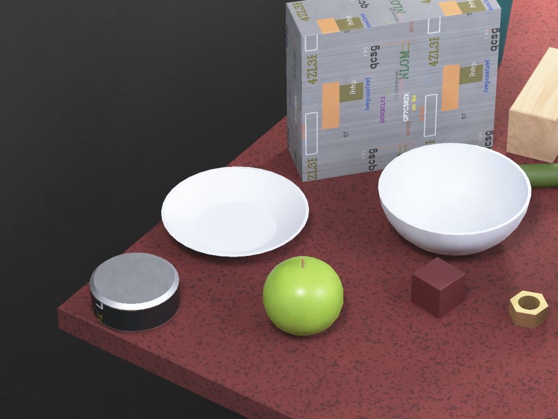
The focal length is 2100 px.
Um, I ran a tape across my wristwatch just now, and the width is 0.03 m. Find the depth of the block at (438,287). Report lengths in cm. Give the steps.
Real size ≈ 5.7 cm
Endpoints: (413, 272), (462, 302)
Size in pixels = sqrt((462 - 413)^2 + (302 - 272)^2) = 57 px
Distance = focal length * real size / size in pixels = 2100 * 5.7 / 57 = 210.0 cm
